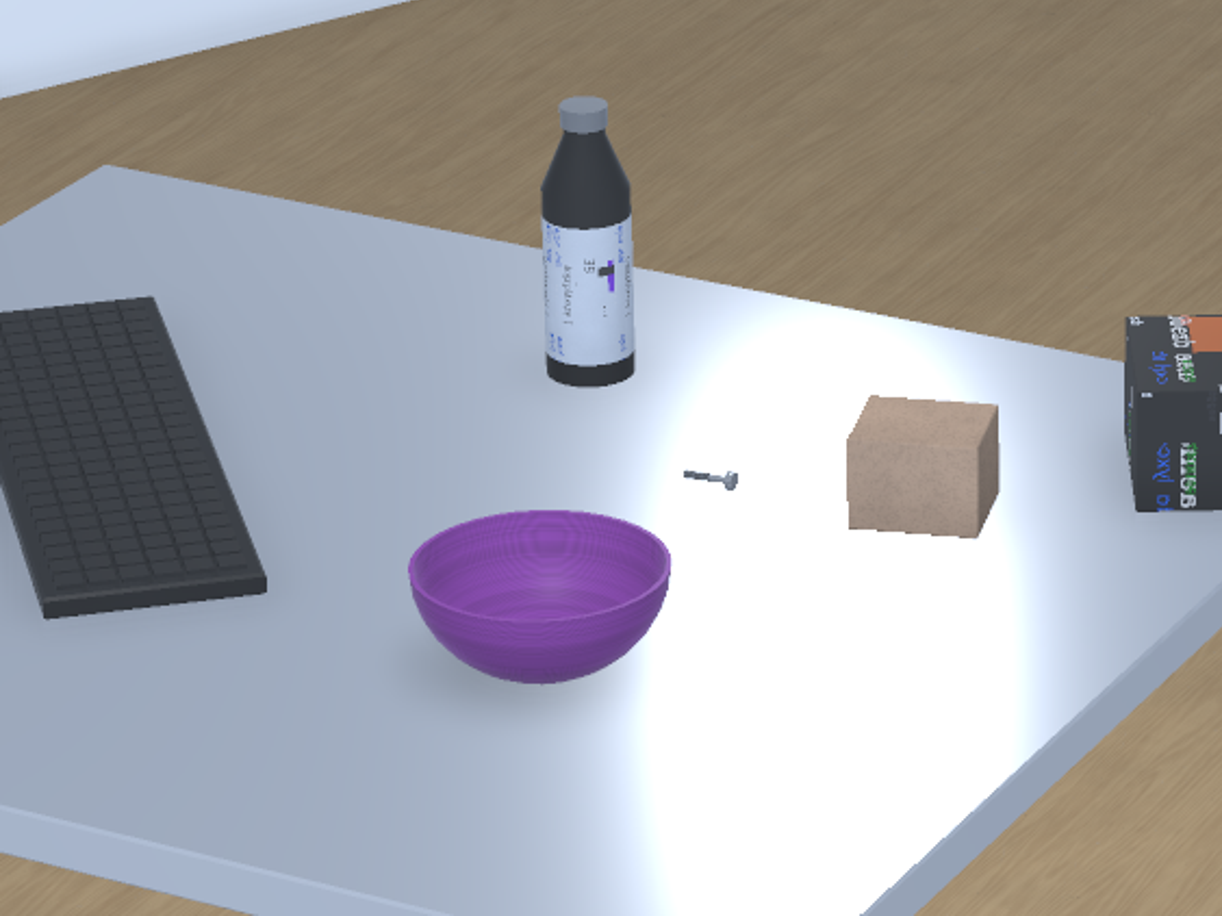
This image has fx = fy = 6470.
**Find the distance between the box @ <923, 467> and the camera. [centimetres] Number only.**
383

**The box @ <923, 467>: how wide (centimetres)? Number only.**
9

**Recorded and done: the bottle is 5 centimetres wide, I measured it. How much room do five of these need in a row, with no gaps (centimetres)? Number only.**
25

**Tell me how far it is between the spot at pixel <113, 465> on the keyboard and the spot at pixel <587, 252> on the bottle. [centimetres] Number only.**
30

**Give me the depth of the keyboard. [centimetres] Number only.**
363

